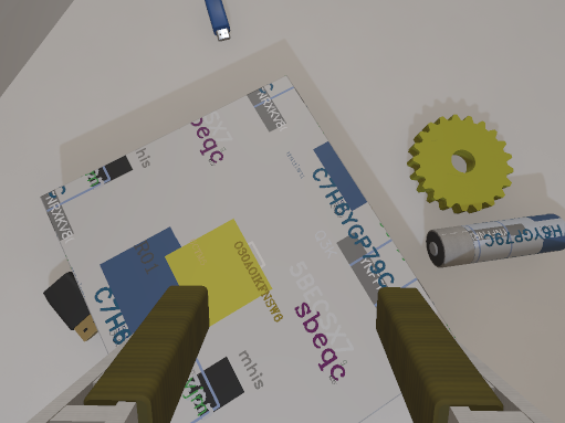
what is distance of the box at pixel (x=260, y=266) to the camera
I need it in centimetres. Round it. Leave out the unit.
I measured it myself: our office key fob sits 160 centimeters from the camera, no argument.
17

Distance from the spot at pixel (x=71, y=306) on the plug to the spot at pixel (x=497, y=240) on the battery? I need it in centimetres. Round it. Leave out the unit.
22

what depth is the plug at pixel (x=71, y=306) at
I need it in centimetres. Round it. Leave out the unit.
18

